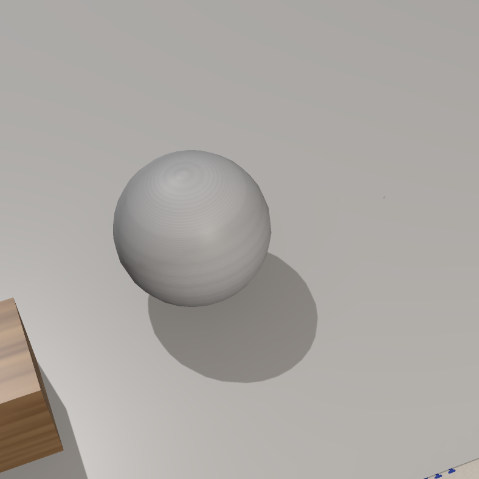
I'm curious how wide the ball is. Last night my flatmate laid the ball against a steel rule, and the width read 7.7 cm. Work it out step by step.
True size ≈ 7.7 cm, as given
There's nothing to calculate: the width is 7.7 cm.
